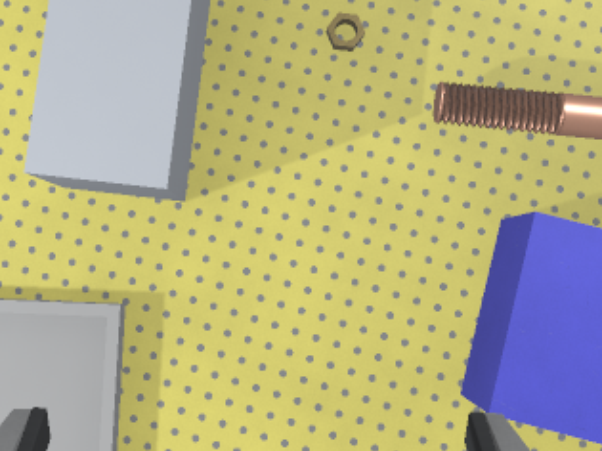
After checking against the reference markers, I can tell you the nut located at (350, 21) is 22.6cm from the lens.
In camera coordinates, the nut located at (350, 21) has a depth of 22.6cm.
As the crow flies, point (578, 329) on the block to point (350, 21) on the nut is 10cm.
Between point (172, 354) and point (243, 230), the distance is 3.9cm.
